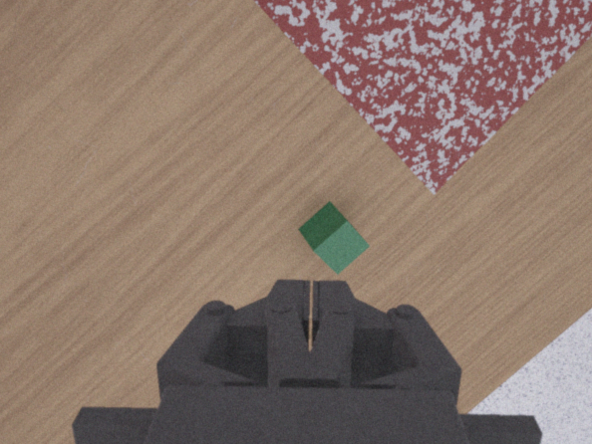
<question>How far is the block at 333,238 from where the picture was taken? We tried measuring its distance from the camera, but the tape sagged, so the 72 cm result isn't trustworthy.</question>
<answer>29.6 cm</answer>
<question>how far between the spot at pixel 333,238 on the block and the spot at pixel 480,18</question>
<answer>13.6 cm</answer>
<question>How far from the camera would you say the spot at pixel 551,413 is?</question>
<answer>238.1 cm</answer>
